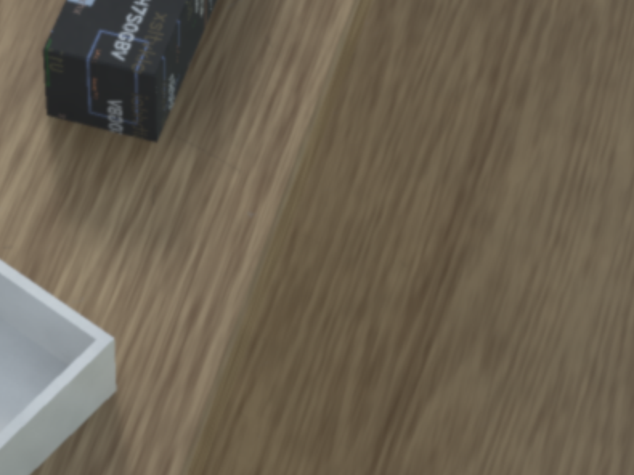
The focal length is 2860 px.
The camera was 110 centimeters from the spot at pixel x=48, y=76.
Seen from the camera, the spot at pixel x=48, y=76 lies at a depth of 110 centimeters.
